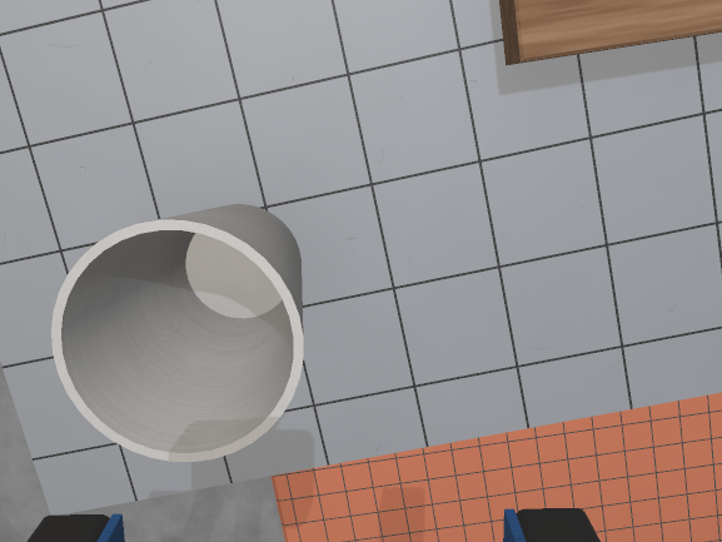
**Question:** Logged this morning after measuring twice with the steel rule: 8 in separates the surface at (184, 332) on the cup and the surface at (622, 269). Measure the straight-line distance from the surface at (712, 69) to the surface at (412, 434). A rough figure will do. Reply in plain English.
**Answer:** It comes to 9 in.

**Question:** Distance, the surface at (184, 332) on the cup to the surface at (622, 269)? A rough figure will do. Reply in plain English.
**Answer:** I get 8 in.

